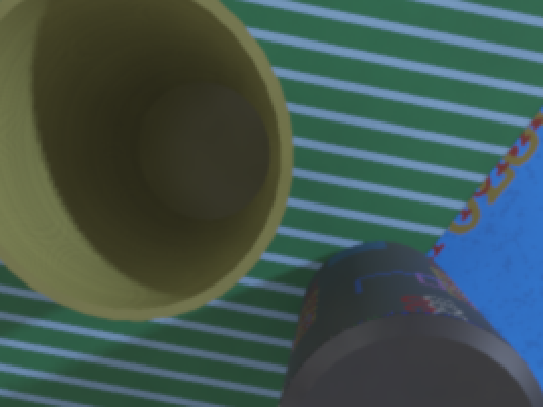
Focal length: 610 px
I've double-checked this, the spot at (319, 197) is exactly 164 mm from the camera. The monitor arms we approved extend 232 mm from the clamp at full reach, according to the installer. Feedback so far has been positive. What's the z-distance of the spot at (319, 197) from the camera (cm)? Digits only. 16.4
